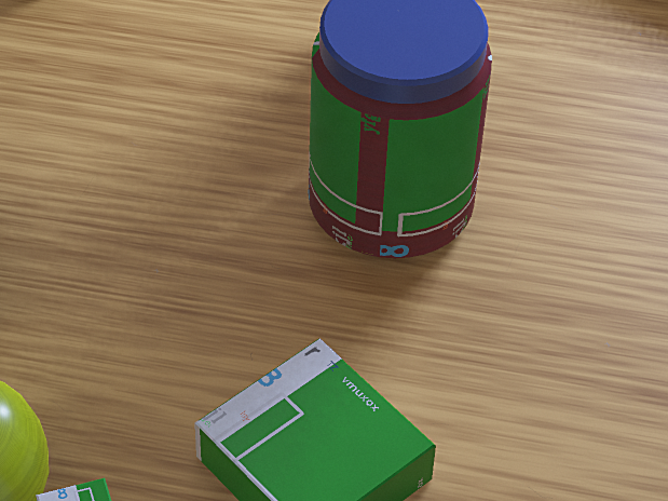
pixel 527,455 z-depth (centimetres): 81
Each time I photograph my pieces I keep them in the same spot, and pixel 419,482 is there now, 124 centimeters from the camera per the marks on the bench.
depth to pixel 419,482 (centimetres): 124
